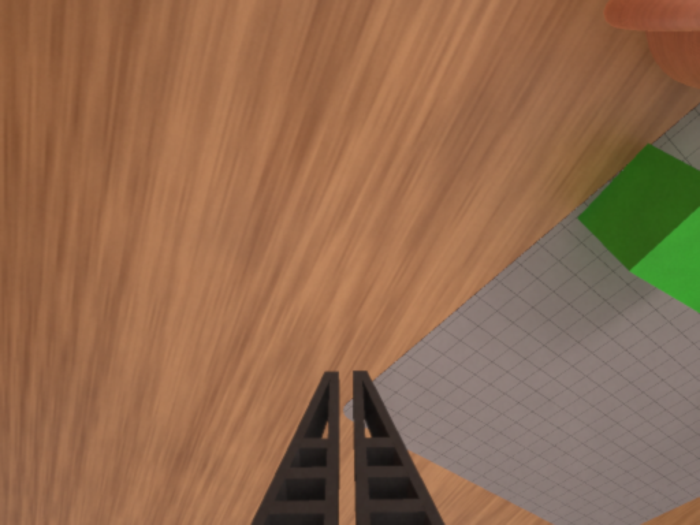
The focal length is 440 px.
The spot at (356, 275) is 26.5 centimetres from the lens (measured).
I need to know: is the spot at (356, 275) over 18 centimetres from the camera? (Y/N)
Y
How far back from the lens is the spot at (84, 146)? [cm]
22.1 centimetres
